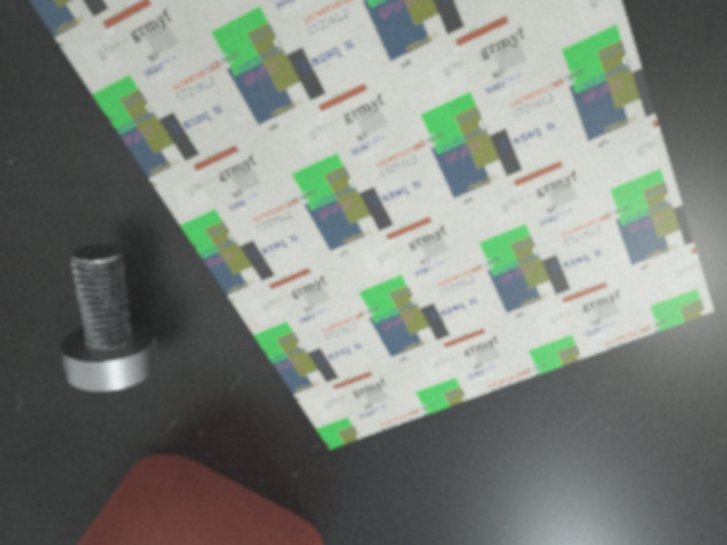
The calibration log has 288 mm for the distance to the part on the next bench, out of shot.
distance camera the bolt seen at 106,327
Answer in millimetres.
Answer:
The depth of the bolt seen at 106,327 is 289 mm.
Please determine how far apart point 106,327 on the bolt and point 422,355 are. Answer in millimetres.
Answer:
The distance from point 106,327 on the bolt to point 422,355 is 143 mm.
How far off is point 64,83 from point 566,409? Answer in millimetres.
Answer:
The direct distance between point 566,409 and point 64,83 works out to 272 mm.
